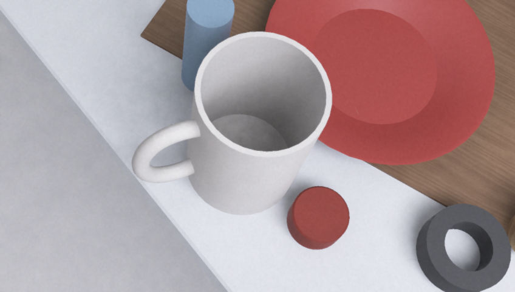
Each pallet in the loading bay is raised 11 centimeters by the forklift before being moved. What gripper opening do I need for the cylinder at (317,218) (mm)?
~40 millimetres

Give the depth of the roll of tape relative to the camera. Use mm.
~446 millimetres

